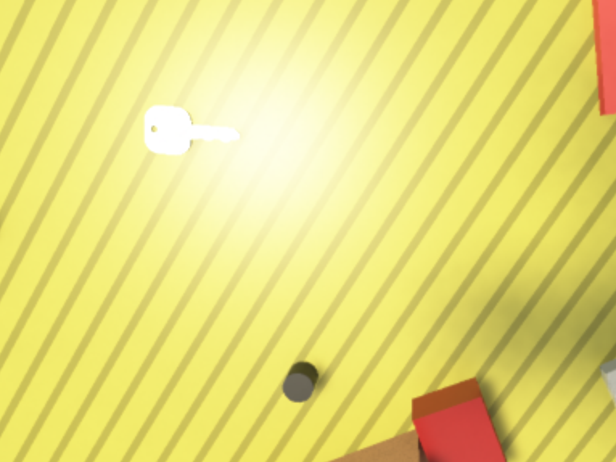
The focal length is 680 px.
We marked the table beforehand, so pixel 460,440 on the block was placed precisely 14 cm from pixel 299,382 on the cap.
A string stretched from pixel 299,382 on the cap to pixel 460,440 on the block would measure 14 cm.
